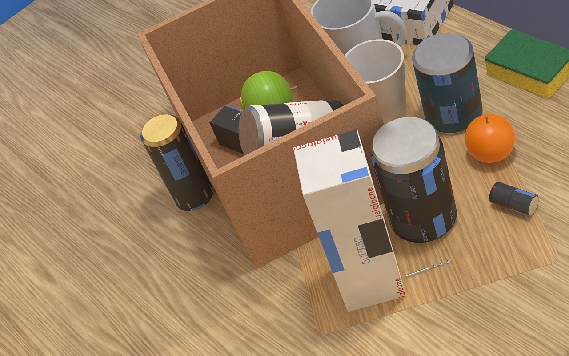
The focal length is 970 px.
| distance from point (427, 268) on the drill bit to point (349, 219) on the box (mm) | 168 |
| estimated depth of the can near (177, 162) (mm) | 1193 |
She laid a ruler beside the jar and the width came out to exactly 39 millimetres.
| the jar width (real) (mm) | 39 |
